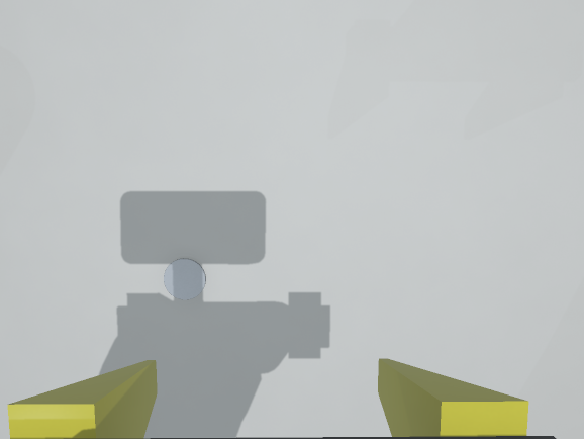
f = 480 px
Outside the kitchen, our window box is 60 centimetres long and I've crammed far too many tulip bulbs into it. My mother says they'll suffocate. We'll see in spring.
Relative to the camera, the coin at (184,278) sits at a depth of 26.3 centimetres.
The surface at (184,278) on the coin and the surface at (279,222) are 6.2 centimetres apart.
